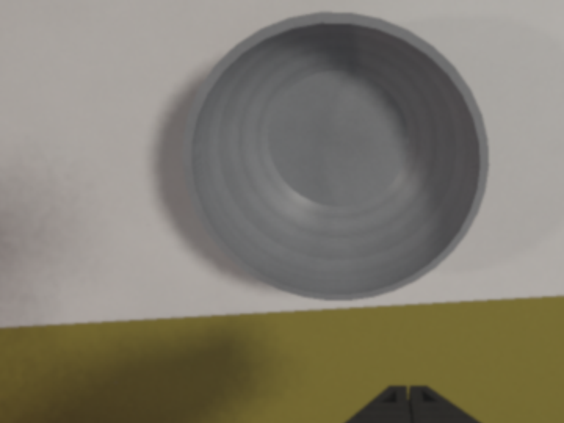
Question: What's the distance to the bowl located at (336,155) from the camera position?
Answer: 0.228 meters

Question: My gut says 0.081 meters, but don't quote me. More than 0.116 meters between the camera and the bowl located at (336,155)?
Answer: Yes

